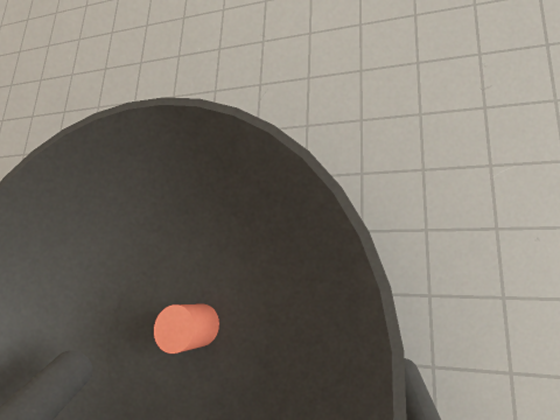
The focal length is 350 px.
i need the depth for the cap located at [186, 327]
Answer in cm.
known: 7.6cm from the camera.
7.6 centimetres
